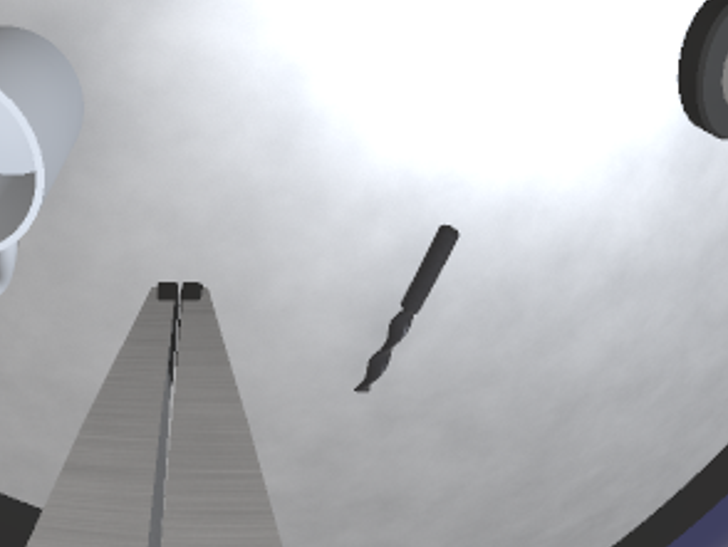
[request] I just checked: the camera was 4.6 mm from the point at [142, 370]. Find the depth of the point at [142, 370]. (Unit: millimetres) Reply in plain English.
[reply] I think there's been a mix-up: it looks like 132 mm, not 4.6 mm.
